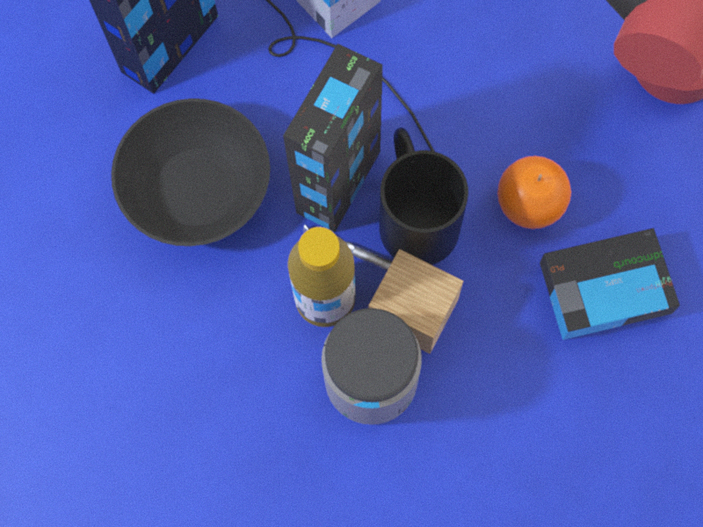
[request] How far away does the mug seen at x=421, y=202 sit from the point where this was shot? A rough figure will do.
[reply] around 100 cm
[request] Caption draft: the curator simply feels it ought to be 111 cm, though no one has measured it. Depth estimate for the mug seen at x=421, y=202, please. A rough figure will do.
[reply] around 100 cm
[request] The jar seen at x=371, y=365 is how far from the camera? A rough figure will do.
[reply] around 86 cm
